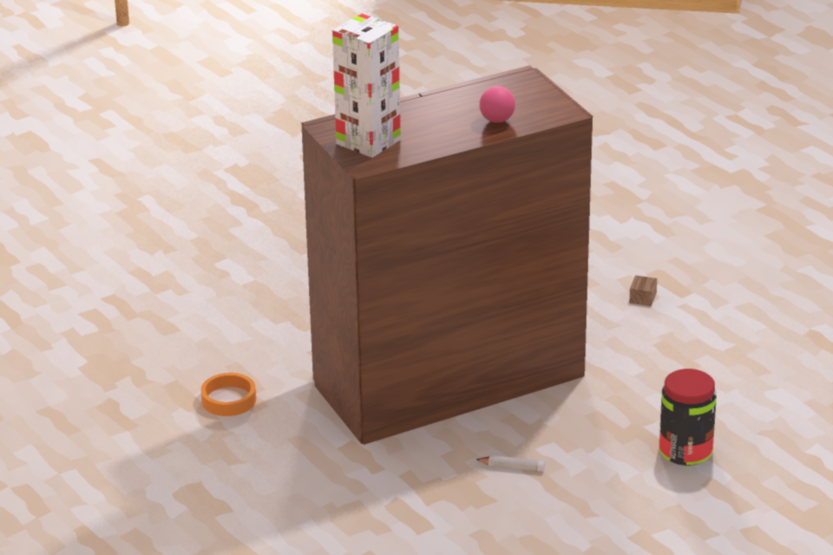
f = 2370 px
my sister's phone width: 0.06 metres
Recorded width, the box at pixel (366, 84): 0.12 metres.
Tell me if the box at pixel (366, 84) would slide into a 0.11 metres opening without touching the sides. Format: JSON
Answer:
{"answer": false}
